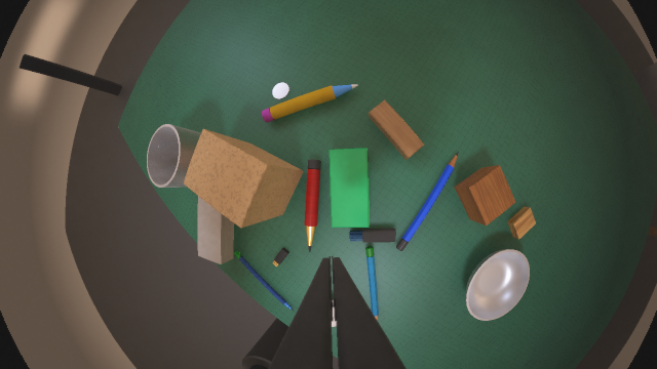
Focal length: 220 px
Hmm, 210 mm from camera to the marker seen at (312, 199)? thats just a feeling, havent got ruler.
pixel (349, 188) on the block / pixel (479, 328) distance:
288 mm
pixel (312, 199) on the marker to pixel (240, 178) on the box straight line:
94 mm
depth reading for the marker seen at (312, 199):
250 mm
